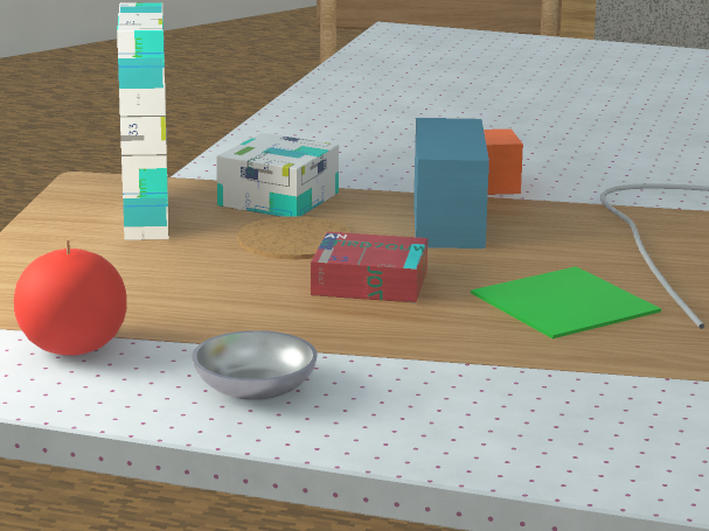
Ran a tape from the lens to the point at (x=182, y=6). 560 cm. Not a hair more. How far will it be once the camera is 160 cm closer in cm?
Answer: 400
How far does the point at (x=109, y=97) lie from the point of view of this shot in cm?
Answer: 484
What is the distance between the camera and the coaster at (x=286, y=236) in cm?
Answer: 154
